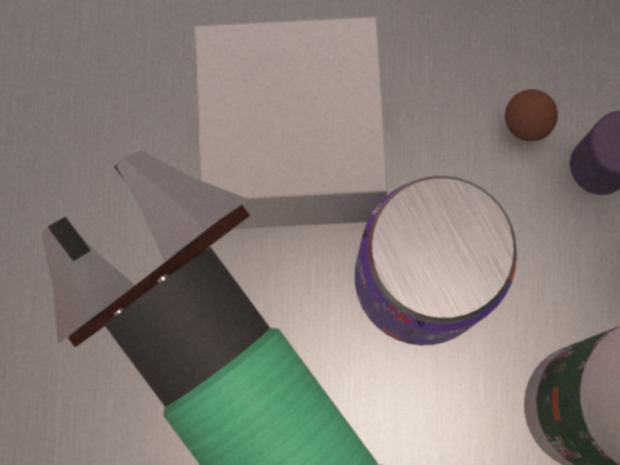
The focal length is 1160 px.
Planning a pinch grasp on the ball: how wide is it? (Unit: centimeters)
Approximately 3.1 centimeters

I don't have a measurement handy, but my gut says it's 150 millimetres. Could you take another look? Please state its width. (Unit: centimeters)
Approximately 3.1 centimeters

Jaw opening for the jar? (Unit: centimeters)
Approximately 8.2 centimeters

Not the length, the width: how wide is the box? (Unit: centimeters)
Approximately 10.2 centimeters

